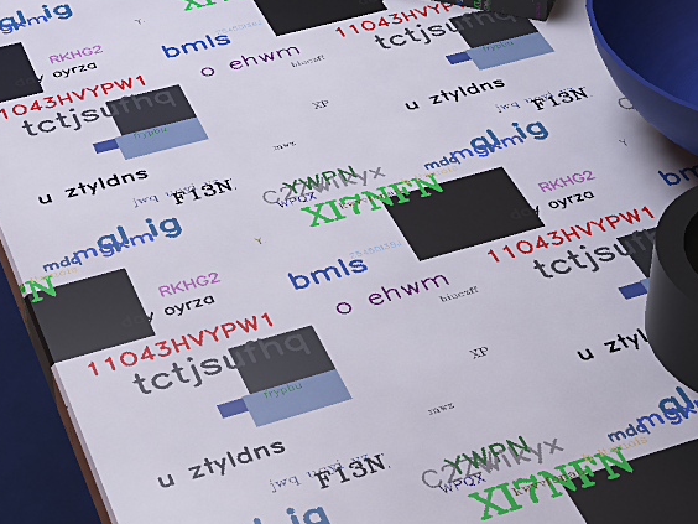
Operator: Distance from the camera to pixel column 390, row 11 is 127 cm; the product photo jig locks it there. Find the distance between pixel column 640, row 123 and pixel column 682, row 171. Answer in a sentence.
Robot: I get 5 cm.
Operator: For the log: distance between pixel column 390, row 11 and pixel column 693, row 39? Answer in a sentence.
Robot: I get 20 cm.
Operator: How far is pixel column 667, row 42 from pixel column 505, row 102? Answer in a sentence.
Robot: It comes to 11 cm.
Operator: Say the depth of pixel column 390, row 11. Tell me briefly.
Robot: Depth: 127 cm.
